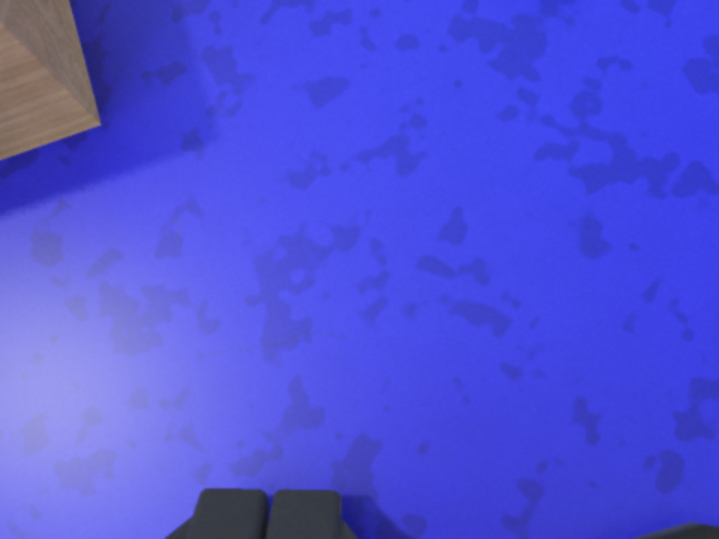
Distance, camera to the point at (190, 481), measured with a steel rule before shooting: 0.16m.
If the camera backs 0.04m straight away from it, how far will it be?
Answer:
0.2m
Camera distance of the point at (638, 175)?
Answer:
about 0.165m
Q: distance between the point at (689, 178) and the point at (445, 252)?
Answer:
about 0.05m
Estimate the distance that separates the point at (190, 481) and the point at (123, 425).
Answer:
about 0.018m
